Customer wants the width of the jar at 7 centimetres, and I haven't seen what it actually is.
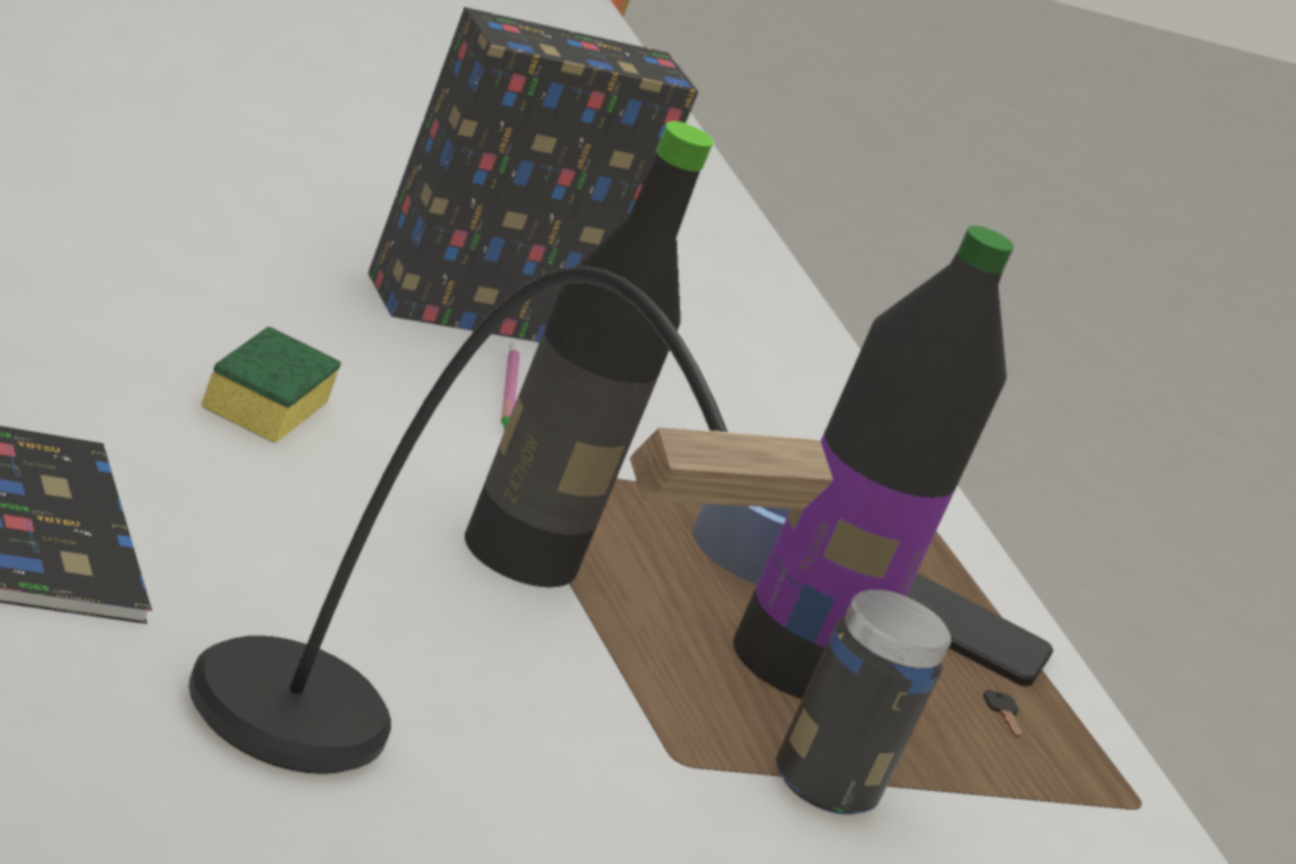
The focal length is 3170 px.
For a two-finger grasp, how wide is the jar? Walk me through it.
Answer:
Distance ≈ 183.8 cm
Edges: (812, 679), (914, 726)
Size in the image = √((914 - 812)² + (726 - 679)²) = 112 px
Physical size = distance · size in the image / focal length = 183.8 · 112 / 3170 = 6.5 cm
